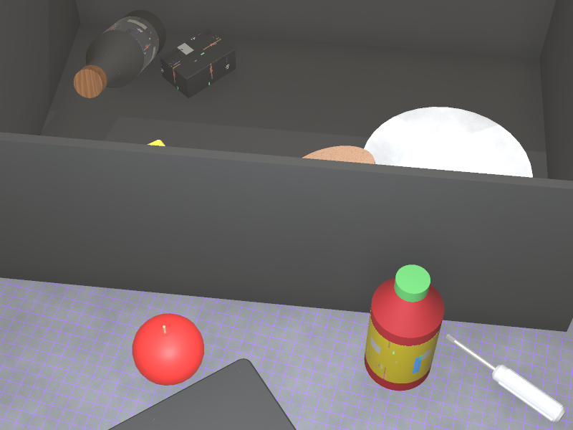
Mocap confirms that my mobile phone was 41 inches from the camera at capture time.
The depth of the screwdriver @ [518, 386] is 35.7 inches.
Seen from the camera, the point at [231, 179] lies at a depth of 32.7 inches.
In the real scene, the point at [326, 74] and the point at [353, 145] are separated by 4.6 inches, point to point.
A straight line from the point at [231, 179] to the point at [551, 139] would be 16.9 inches long.
